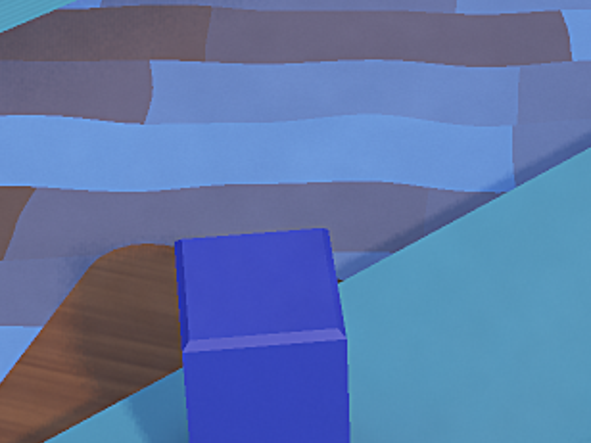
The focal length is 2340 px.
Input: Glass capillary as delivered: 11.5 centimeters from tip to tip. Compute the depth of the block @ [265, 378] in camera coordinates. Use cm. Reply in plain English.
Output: Seen from the camera, the block @ [265, 378] lies at a depth of 40.3 centimeters.
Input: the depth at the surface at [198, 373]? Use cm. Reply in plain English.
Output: The distance between the lens and the surface at [198, 373] is 40.1 centimeters.
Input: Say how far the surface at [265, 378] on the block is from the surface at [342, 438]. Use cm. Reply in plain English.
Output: In the real scene, the surface at [265, 378] on the block and the surface at [342, 438] are separated by 2 centimeters, point to point.
